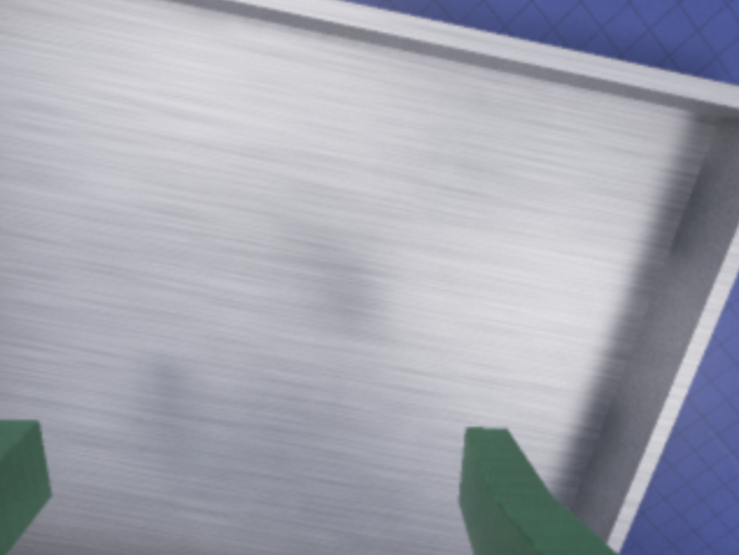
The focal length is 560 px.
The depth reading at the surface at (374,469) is 8 inches.
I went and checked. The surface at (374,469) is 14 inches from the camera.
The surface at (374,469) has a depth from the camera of 14 inches.
